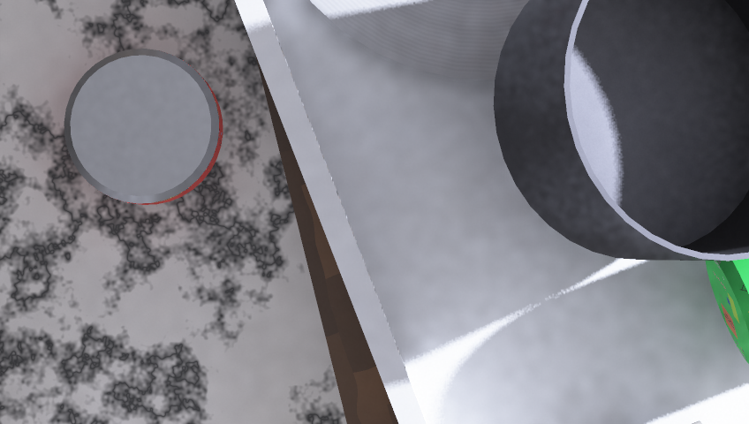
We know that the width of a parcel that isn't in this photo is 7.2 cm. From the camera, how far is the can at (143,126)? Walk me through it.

Real span ~ 8.6 cm
Opposite edges: (68, 101), (218, 151)
Span in pixels = sqrt((218 - 68)**2 + (151 - 101)**2) = 158 px
Focal length ~ 1940 px
Distance = focal length * real span / span in pixels = 1940 * 8.6 / 158 = 105.6 cm
